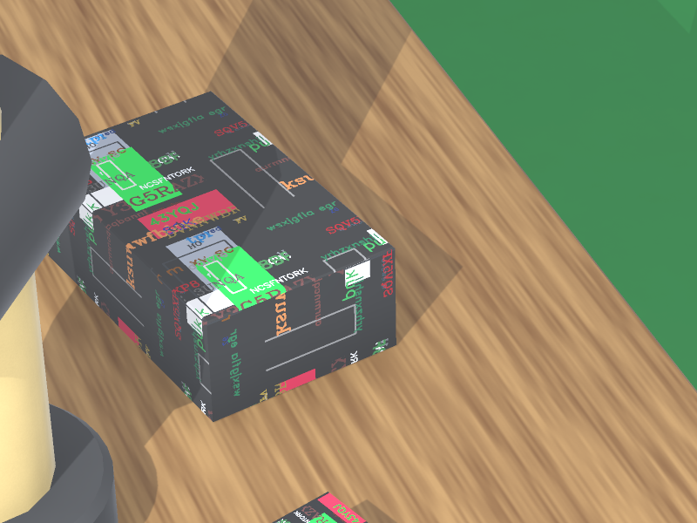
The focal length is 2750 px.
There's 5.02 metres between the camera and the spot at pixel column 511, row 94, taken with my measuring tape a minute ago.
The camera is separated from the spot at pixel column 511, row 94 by 5.02 metres.
